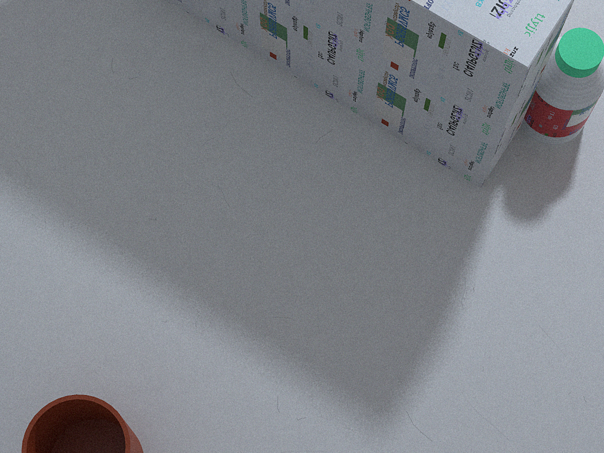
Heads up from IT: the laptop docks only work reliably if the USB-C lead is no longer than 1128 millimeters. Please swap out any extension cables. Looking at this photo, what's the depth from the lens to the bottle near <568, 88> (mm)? ~866 millimeters
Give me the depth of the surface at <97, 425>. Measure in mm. ~878 millimeters
